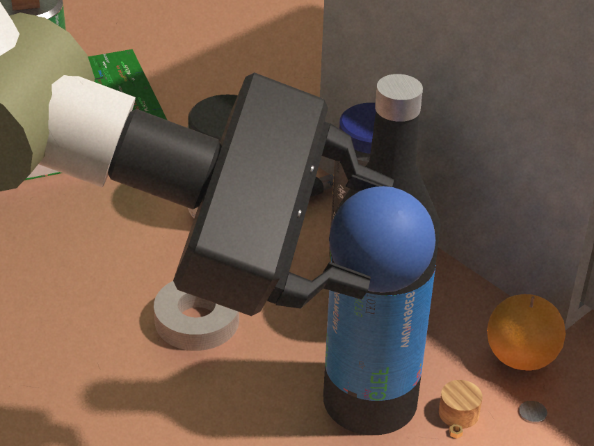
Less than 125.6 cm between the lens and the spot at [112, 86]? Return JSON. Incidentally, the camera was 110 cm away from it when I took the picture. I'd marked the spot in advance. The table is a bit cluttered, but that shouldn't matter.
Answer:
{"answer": true}
